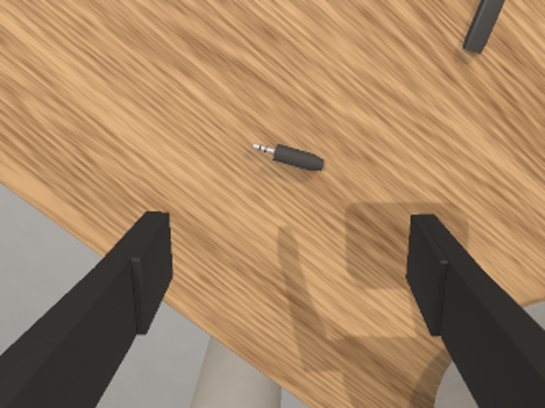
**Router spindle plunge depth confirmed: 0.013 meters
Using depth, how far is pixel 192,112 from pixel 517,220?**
Around 0.214 meters

